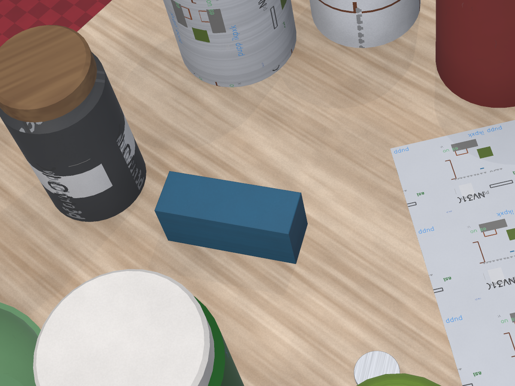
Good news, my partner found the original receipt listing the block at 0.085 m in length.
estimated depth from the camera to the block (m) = 0.547
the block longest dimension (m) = 0.085
